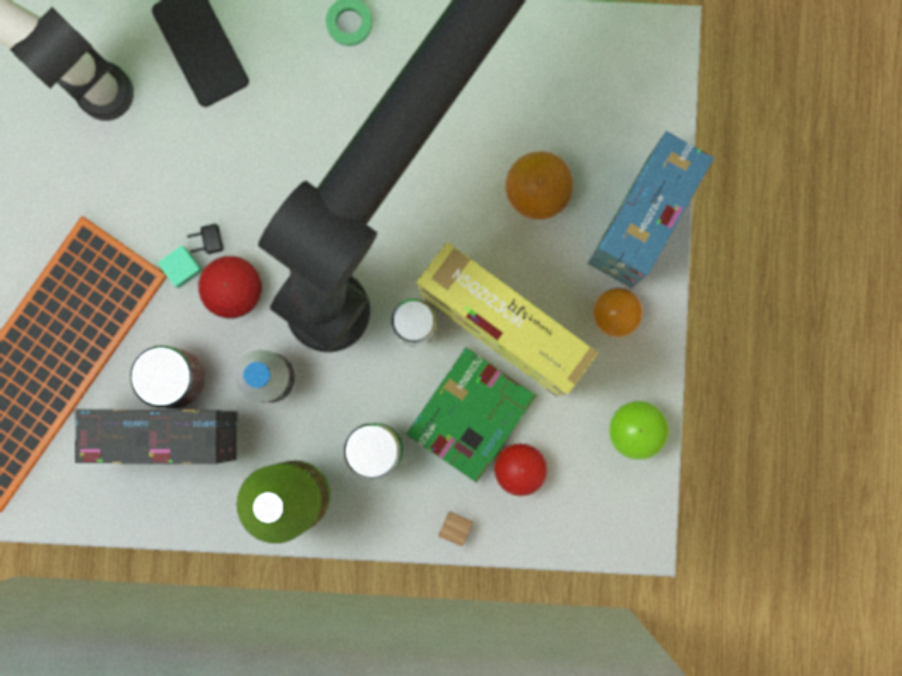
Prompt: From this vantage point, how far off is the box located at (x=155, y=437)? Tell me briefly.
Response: 2.11 meters, roughly.

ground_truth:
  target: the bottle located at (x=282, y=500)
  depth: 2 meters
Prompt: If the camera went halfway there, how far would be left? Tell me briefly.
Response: That would be 1 meter.

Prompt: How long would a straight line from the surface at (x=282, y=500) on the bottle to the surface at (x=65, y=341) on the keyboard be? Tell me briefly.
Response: It comes to 0.44 meters.

